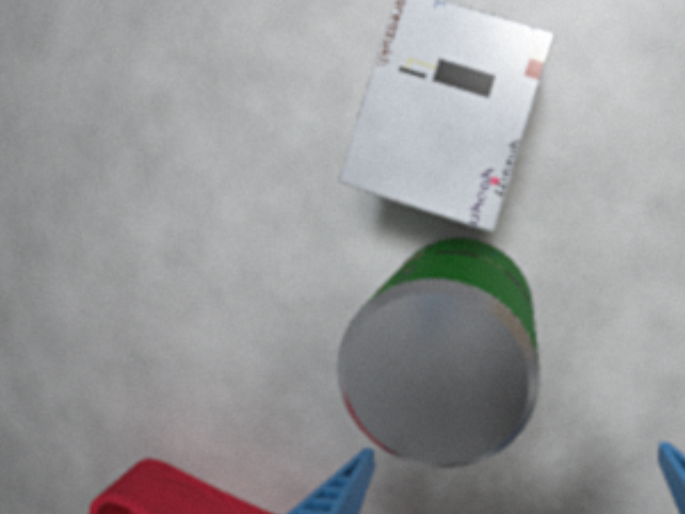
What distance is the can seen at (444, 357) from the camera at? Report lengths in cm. 22.3 centimeters.
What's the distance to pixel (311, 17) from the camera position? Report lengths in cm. 32.6 centimeters.
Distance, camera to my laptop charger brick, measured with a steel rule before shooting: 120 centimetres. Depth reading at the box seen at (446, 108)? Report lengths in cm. 22.5 centimeters.
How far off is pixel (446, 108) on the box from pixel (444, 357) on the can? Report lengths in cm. 8.9 centimeters.
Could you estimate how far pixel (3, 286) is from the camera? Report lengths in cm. 41.4 centimeters.
